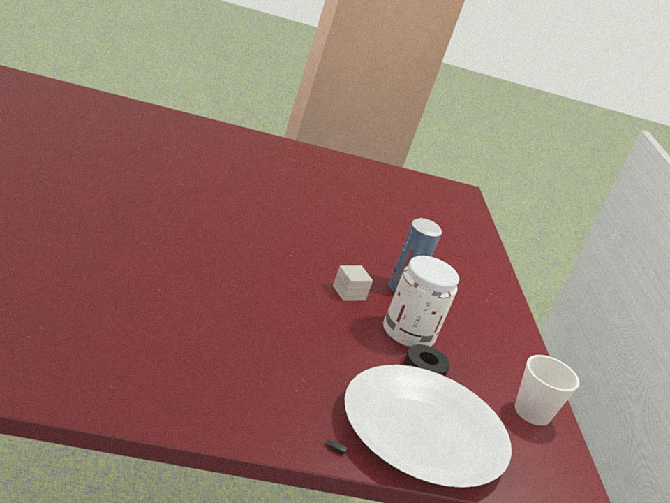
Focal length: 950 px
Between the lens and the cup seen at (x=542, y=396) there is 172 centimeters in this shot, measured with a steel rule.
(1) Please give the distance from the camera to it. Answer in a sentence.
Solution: Measured from the camera, the cup seen at (x=542, y=396) is 172 centimeters away.
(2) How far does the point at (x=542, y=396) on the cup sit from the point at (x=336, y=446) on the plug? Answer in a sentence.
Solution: As the crow flies, the point at (x=336, y=446) on the plug to the point at (x=542, y=396) on the cup is 42 centimeters.
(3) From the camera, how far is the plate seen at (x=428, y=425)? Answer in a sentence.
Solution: The z-distance from the camera to the plate seen at (x=428, y=425) is 165 centimeters.
